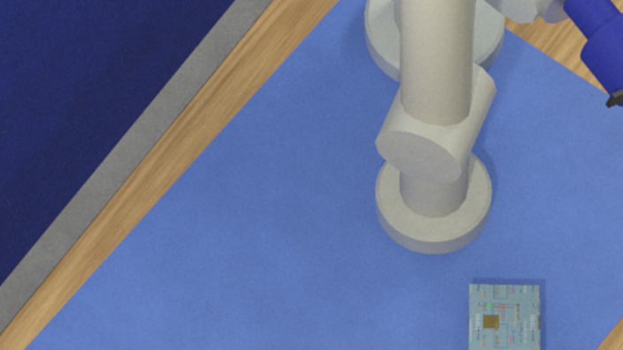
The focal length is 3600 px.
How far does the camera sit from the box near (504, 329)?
3.53 m.
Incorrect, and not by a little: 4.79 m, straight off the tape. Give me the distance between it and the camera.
4.79 m.
